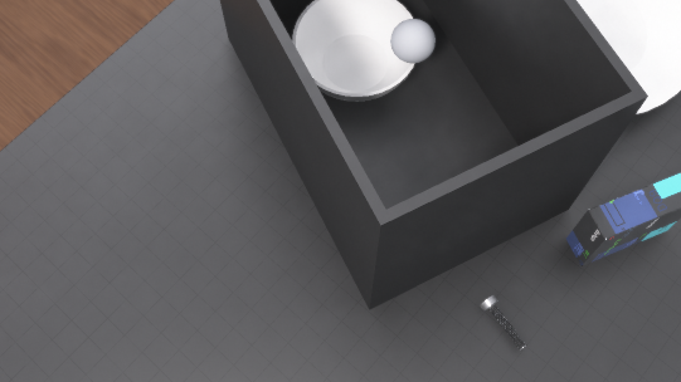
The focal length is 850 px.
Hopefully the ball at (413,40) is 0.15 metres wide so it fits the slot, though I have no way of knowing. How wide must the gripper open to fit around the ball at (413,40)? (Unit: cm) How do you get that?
Distance from the camera ~ 74.9 cm
Opposite edges: (390, 40), (434, 40)
Apparent size = 434 - 390 = 44 px
Physical size = distance from the camera * apparent size / focal length = 74.9 * 44 / 850 = 3.9 cm
